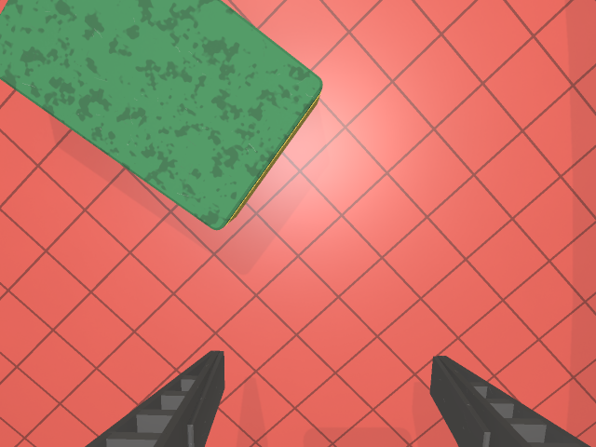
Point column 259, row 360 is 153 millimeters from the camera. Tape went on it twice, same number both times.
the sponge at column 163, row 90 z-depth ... 109 millimeters.
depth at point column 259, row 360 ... 153 millimeters.
